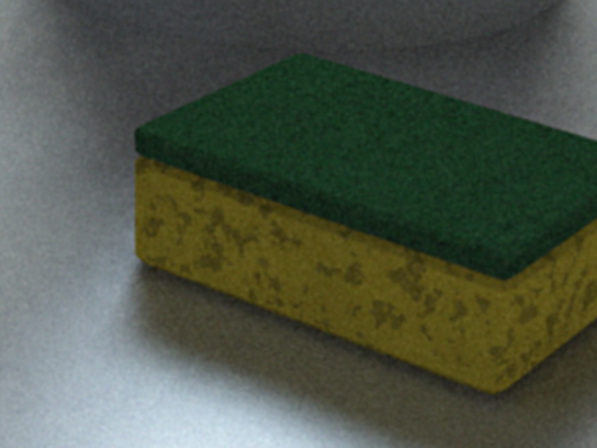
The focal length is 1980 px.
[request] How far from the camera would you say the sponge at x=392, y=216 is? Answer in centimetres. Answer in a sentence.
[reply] The sponge at x=392, y=216 is at a depth of 38.3 centimetres.
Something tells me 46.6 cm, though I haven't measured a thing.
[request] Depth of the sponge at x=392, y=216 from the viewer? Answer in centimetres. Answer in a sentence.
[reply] The sponge at x=392, y=216 is at a depth of 38.3 centimetres.
